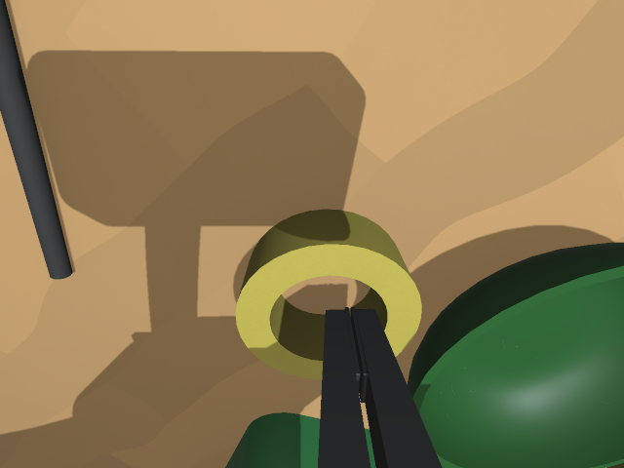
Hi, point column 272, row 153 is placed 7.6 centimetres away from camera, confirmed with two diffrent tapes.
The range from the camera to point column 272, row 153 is 7.6 centimetres.
